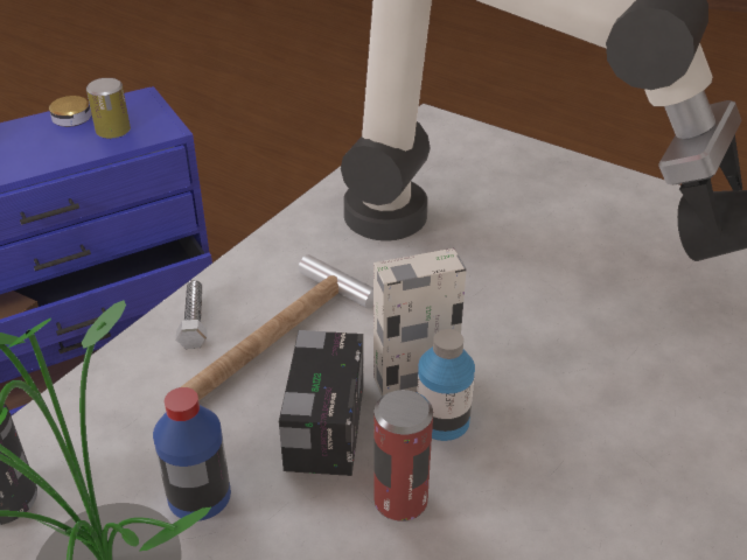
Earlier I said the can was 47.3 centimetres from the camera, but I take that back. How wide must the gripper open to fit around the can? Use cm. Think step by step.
Distance ≈ 83.5 cm
Edges: (374, 455), (430, 455)
Apparent size = 430 - 374 = 56 px
Focal length ≈ 920 px
Physical size = distance * apparent size / focal length = 83.5 * 56 / 920 = 5.1 cm
